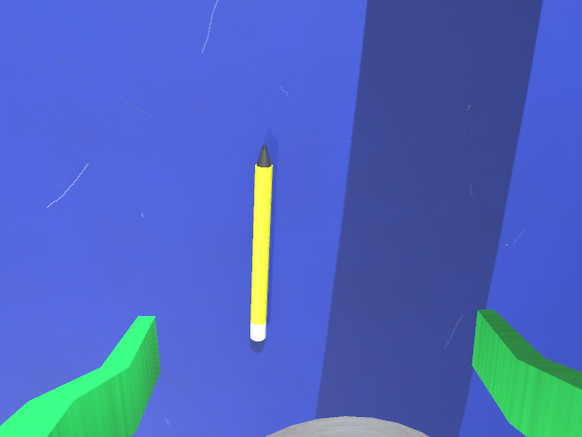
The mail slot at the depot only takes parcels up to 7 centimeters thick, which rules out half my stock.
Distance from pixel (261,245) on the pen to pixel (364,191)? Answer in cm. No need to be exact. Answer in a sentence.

The 3D distance between pixel (261,245) on the pen and pixel (364,191) comes to 7 centimeters.

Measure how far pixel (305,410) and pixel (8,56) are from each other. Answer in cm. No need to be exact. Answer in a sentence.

The vector from pixel (305,410) to pixel (8,56) has a length of 28 centimeters.

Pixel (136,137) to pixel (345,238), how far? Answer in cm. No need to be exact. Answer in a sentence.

Pixel (136,137) and pixel (345,238) are 13 centimeters apart.

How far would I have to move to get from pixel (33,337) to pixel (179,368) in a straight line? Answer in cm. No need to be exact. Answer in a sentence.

Between pixel (33,337) and pixel (179,368), the distance is 9 centimeters.

